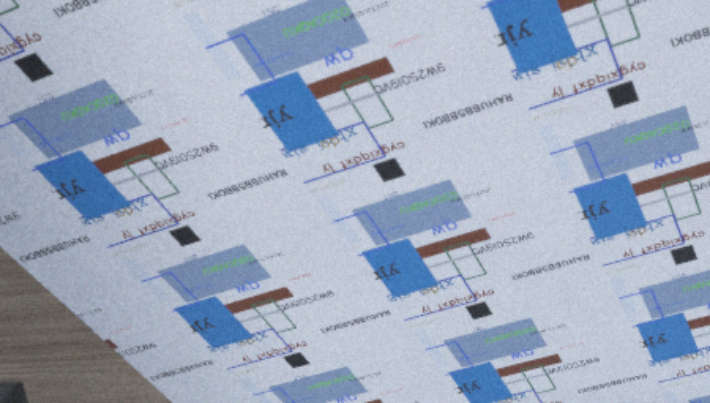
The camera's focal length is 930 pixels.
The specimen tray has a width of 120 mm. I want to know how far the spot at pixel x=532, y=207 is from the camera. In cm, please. ~20.6 cm
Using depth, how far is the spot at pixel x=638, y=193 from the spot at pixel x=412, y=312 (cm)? ~6.5 cm
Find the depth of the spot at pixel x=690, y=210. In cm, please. ~20.3 cm
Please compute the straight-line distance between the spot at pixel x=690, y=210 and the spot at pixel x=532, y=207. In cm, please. ~3.6 cm
